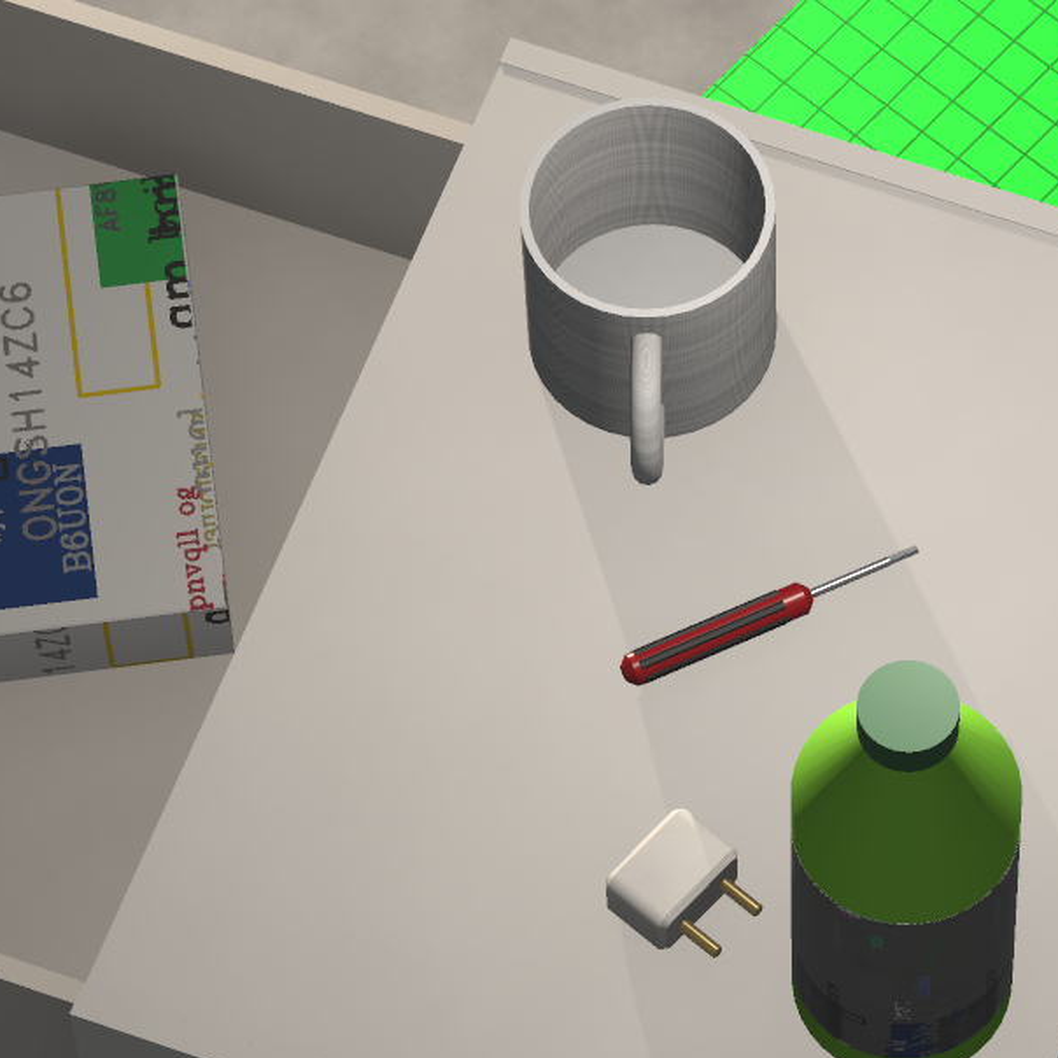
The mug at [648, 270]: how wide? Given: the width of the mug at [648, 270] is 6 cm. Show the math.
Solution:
Real size ~ 6.0 cm (given)
No estimate is needed, so the answer is 6.0 cm.
